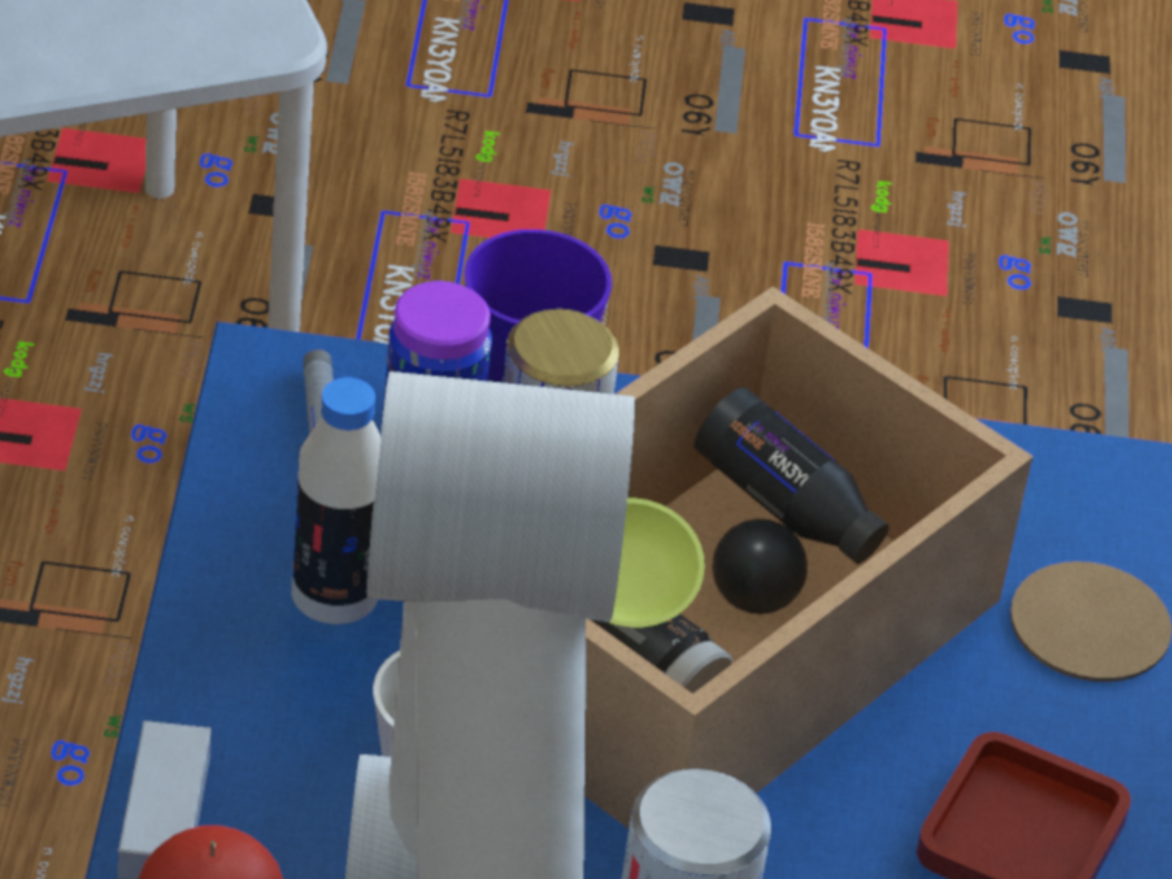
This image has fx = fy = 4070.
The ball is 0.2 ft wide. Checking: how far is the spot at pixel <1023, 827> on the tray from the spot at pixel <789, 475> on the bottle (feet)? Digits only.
0.9

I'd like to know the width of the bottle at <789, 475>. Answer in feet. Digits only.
0.2

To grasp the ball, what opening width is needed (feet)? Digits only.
0.2

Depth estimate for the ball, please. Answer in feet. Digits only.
8.6

